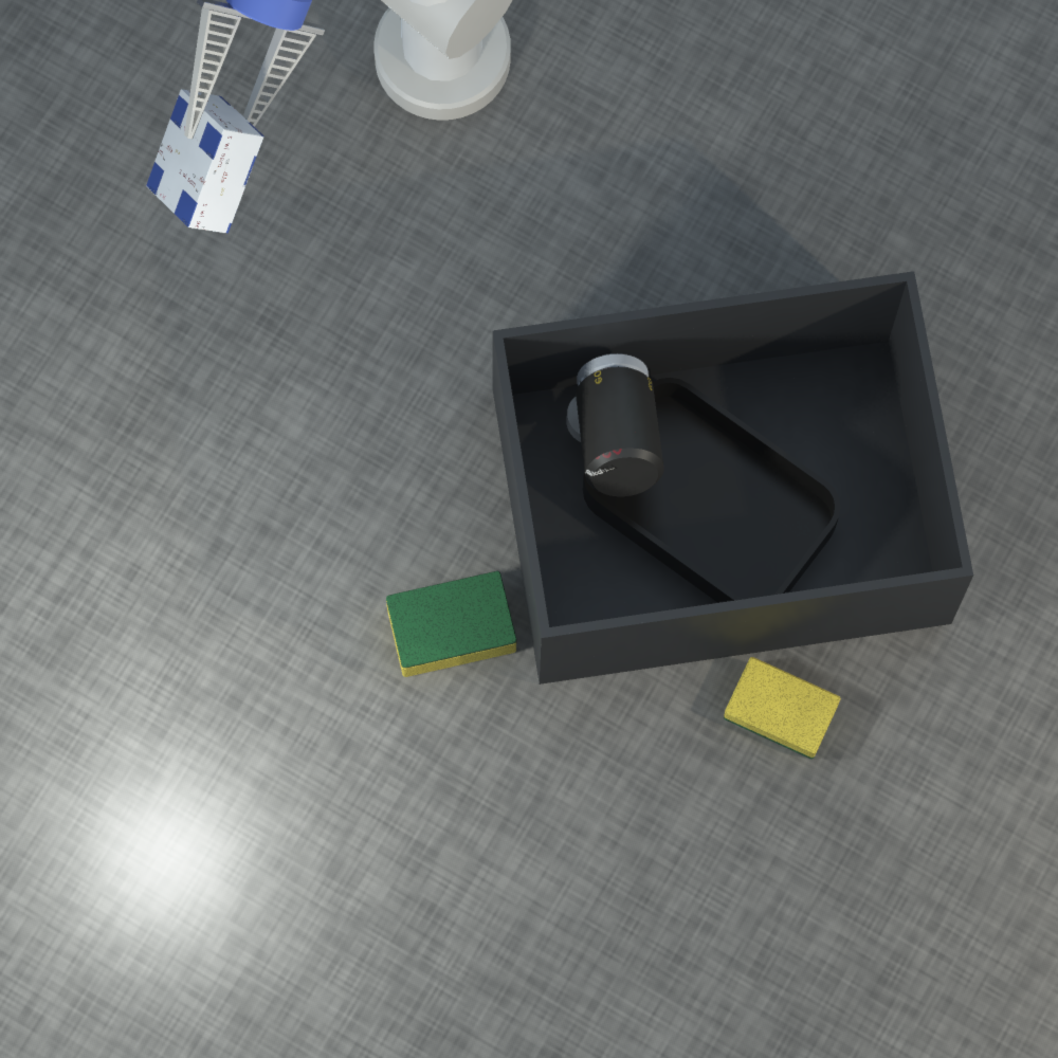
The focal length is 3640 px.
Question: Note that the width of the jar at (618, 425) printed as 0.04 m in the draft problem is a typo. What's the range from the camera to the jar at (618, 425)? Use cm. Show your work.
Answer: Actual size ≈ 7.2 cm
Edges: (580, 429), (657, 420)
Apparent size = √((657 − 580)² + (429 − 420)²) = 78 px
Depth = focal length × actual size ÷ apparent size = 3640 × 7.2 ÷ 78 = 336.0 cm
